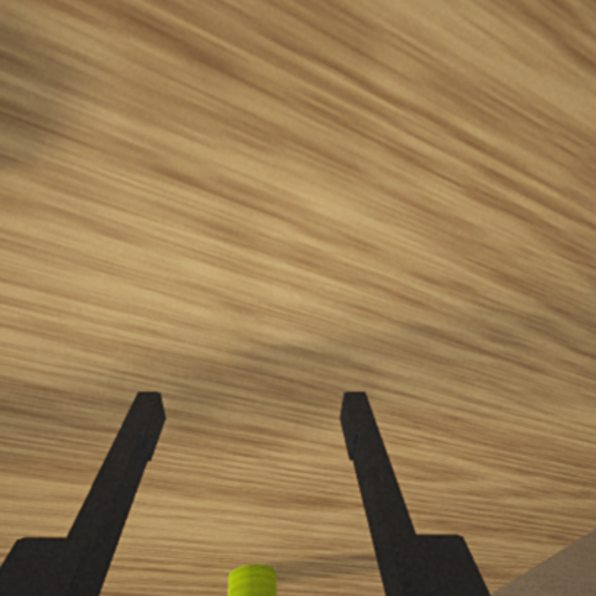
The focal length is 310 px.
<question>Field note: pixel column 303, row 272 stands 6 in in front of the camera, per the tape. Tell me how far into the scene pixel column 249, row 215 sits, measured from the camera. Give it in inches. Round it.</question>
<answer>5</answer>
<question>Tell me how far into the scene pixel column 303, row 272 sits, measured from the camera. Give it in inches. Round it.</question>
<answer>6</answer>
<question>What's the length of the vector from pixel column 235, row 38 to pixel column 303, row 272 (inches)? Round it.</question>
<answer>4</answer>
